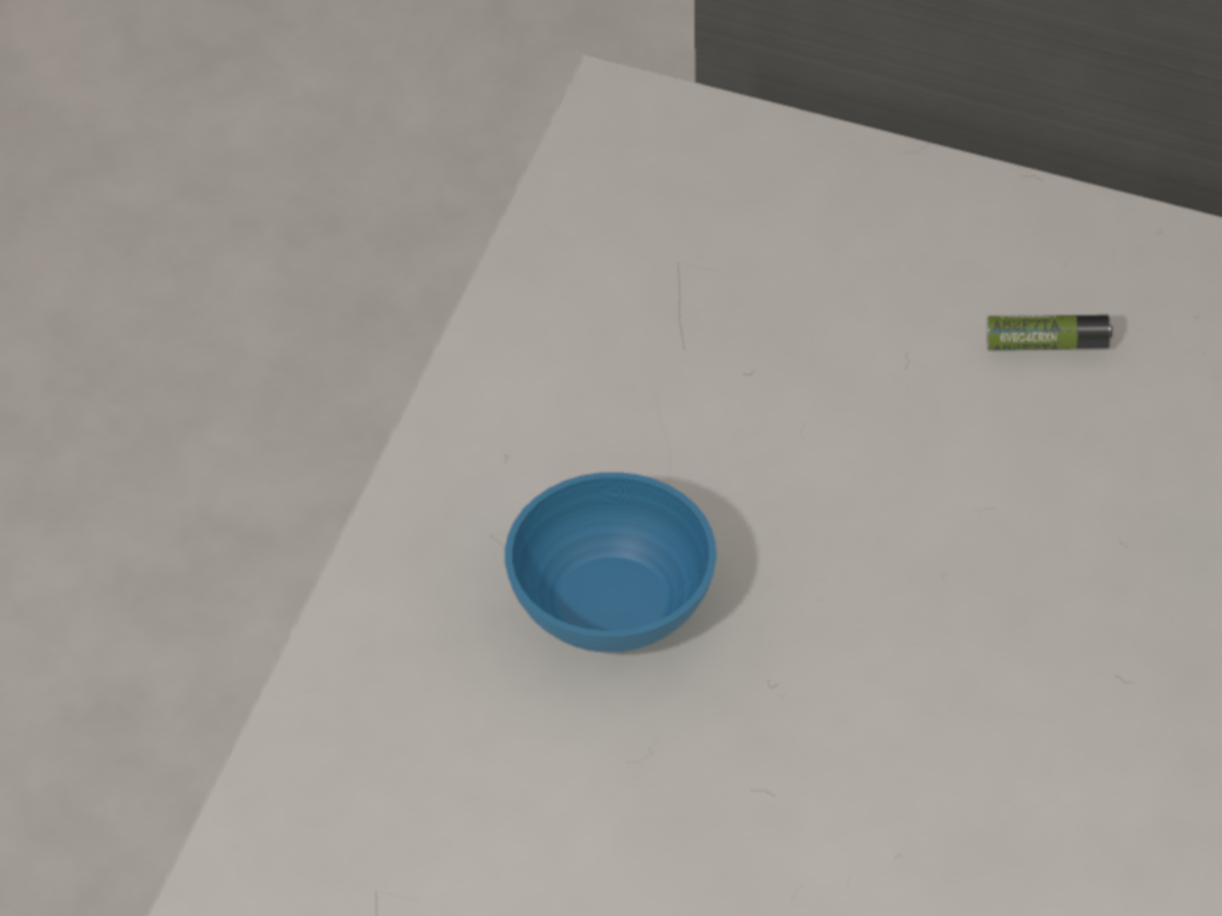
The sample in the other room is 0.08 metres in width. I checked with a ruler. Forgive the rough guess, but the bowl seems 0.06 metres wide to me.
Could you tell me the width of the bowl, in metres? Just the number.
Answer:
0.08
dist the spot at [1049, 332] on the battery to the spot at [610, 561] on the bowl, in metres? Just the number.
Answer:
0.21
